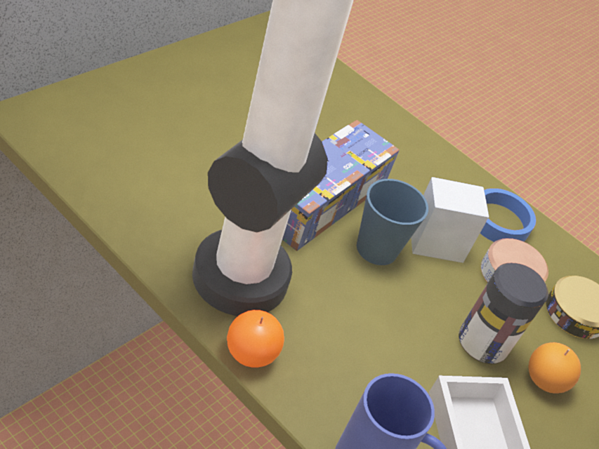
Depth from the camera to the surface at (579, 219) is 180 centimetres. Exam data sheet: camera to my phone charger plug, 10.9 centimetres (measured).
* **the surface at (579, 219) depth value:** 180 centimetres
